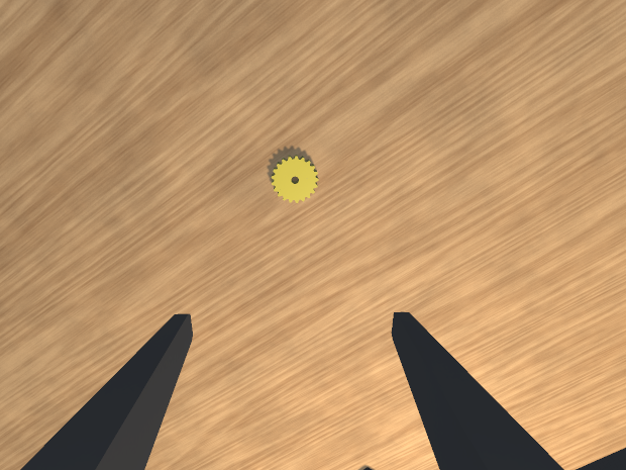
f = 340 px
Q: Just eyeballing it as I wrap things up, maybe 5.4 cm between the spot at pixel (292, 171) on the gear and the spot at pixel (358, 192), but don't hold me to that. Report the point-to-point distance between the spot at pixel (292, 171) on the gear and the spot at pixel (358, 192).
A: Roughly 6.2 cm
